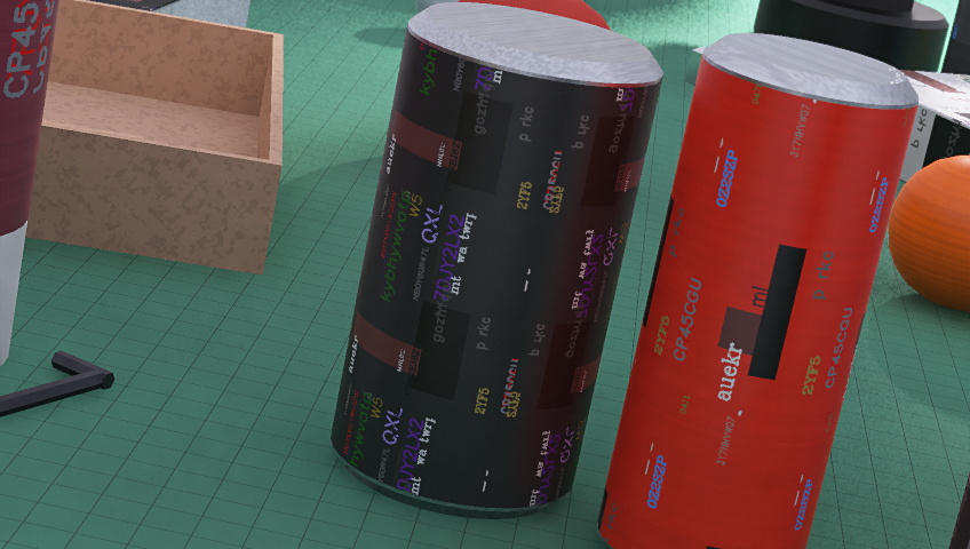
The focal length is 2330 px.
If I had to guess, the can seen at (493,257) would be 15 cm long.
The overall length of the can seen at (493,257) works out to 13.3 cm.
